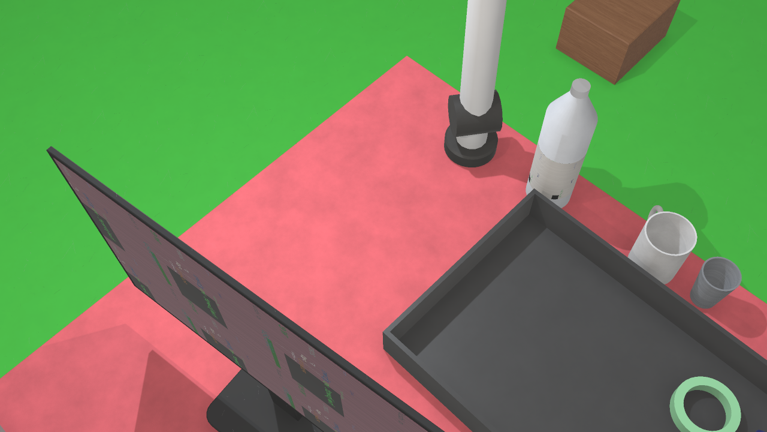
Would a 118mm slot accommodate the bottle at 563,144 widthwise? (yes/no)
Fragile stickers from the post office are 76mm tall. yes
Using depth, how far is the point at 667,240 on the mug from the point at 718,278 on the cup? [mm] 109mm
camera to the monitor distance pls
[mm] 972mm
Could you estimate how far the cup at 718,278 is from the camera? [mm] 1342mm
